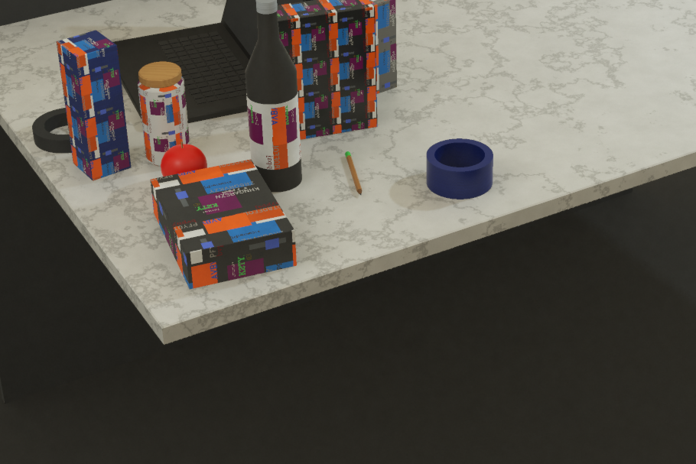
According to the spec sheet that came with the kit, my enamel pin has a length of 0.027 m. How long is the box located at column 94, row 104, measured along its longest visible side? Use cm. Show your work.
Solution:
Distance from the camera ≈ 228.5 cm
Edge pixels: (85, 33), (105, 176)
Apparent size = √((105 − 85)² + (176 − 33)²) = 144 px
Focal length ≈ 1500 px
Real size = distance from the camera × apparent size ÷ focal length = 228.5 × 144 ÷ 1500 = 21.9 cm
